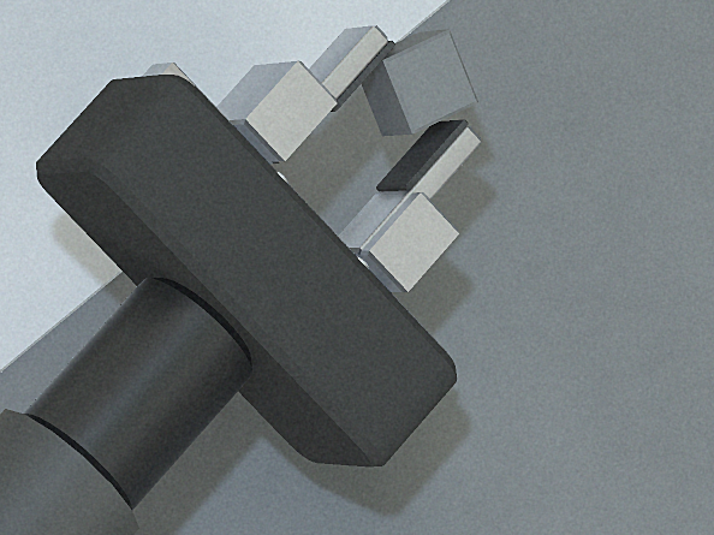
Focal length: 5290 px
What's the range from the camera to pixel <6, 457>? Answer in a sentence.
Pixel <6, 457> sits 145 cm from the camera.
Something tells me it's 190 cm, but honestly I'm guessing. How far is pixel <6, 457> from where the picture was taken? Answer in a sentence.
The distance between the lens and pixel <6, 457> is 145 cm.
